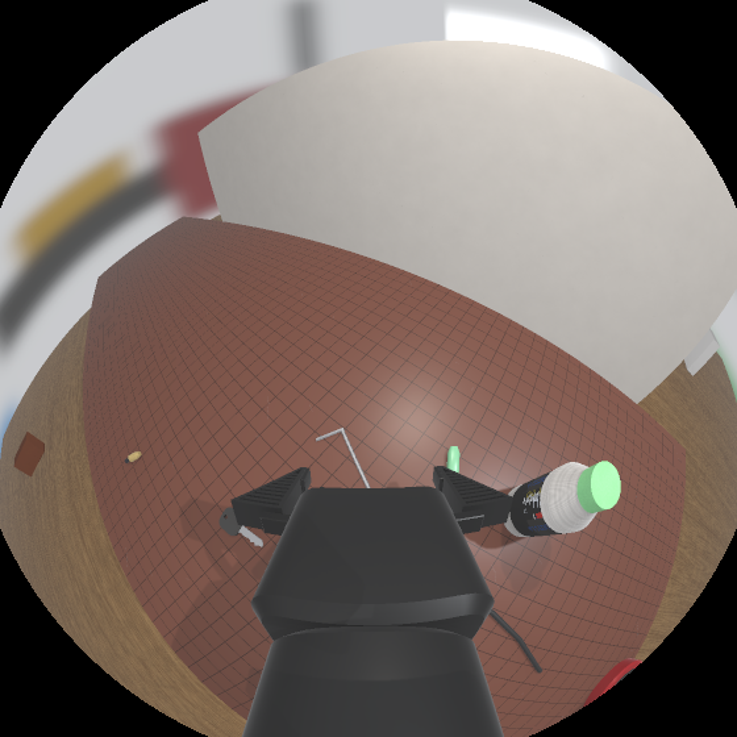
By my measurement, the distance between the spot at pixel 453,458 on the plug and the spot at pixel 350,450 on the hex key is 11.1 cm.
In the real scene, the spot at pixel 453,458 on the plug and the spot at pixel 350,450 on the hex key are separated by 11.1 cm, point to point.
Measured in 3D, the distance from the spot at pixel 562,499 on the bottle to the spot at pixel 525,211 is 59.3 cm.
